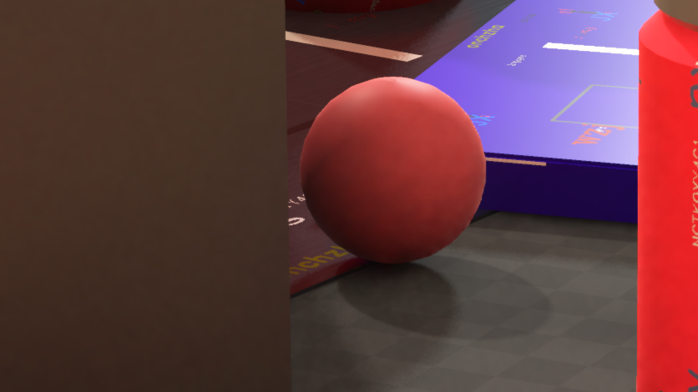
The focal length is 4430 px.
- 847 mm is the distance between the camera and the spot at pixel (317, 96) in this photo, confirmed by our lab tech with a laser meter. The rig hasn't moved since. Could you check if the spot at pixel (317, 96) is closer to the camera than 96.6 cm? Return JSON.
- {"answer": true}
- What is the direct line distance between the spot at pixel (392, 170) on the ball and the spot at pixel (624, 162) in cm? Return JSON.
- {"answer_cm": 5.5}
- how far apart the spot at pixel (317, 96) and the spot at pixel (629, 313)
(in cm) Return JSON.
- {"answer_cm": 14.2}
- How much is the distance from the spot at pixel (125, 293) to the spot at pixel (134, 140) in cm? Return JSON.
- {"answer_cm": 2.2}
